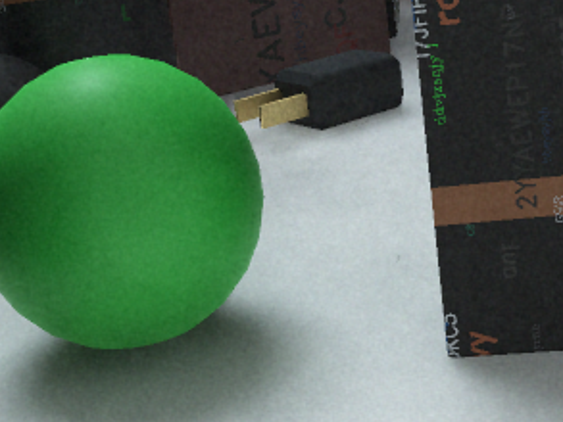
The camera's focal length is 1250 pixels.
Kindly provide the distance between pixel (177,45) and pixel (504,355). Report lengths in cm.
22.6 centimetres
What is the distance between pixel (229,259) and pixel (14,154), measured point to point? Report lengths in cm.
4 centimetres
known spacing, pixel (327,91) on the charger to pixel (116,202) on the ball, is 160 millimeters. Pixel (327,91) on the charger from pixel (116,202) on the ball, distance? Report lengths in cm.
16 centimetres
